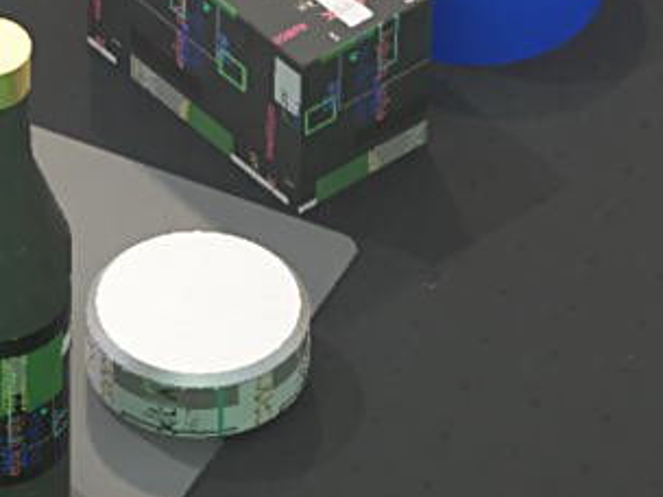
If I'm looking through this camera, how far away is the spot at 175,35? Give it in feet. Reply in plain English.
9.2 ft, roughly.
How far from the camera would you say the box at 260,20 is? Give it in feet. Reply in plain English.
Somewhere near 9.1 ft.
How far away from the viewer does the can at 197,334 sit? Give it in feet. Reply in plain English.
It's roughly 8.8 ft from the lens.
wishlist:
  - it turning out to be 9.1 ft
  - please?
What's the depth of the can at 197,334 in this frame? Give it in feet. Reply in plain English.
8.8 ft from the camera.
